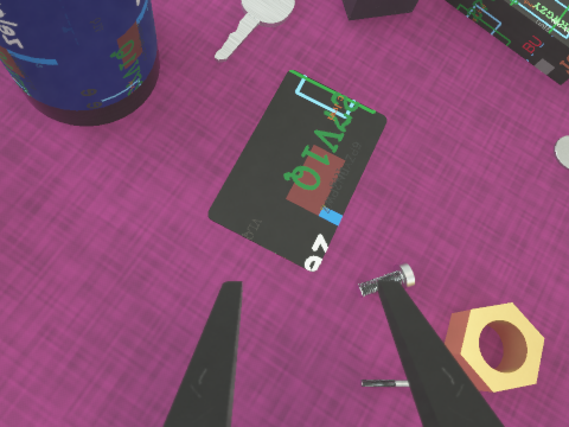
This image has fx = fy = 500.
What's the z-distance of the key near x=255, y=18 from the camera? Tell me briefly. Maybe 24.6cm.
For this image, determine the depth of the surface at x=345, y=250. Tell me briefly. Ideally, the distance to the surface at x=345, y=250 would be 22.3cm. The surface at x=345, y=250 sits about 22.2cm away.
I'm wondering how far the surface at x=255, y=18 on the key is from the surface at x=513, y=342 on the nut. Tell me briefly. It comes to 18.9cm.
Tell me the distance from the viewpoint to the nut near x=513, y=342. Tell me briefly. It's 21.2cm away.
